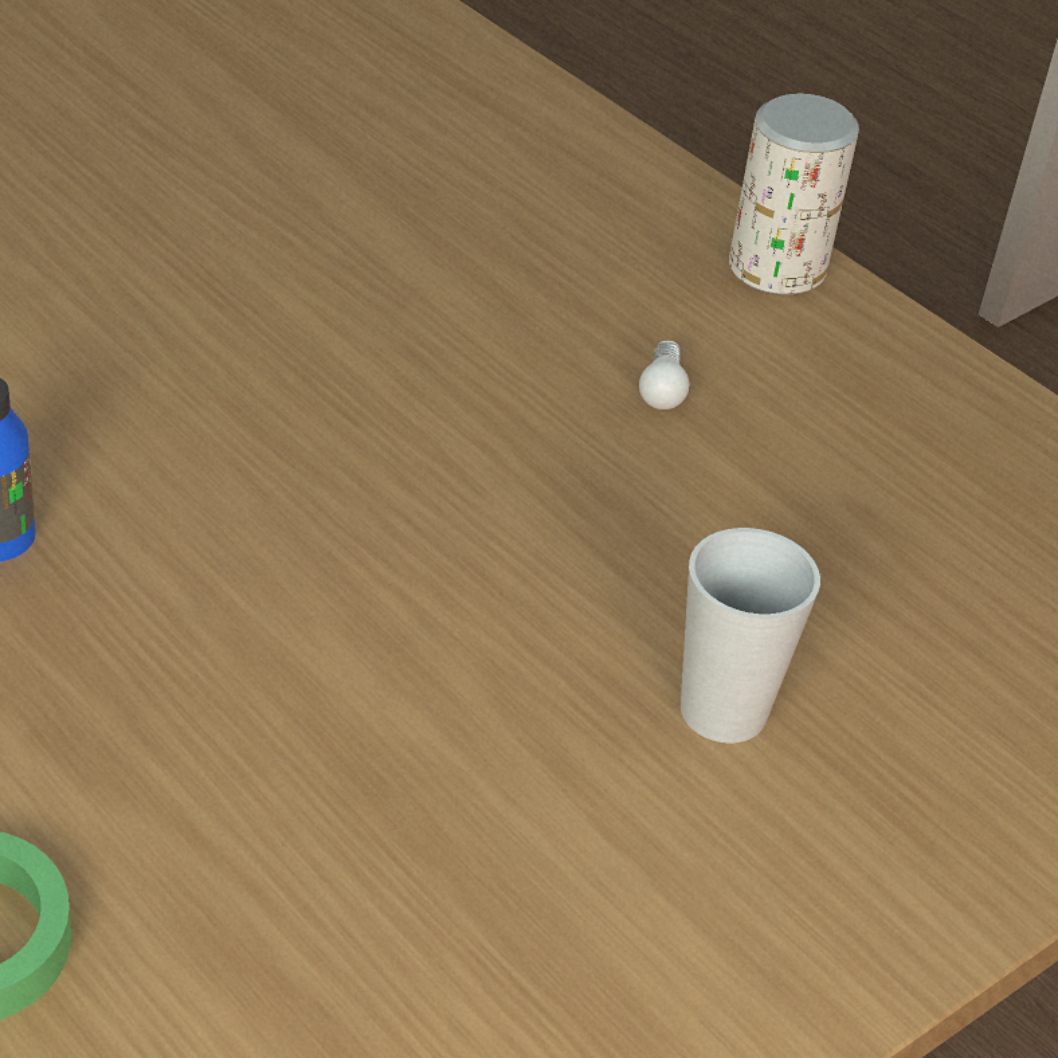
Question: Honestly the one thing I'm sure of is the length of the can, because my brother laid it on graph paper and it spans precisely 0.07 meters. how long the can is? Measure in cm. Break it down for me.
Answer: Actual size = 7.0 cm (as stated)
So the length is 7.0 cm.
